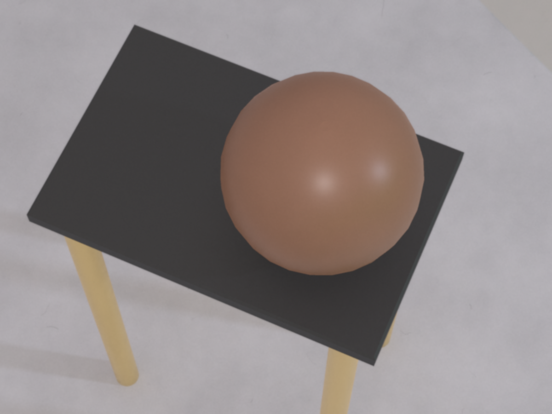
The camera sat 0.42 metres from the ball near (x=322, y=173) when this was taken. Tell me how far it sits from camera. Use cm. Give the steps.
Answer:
Depth ≈ 42.0 cm (given)
There's nothing to calculate: the depth is 42.0 cm.
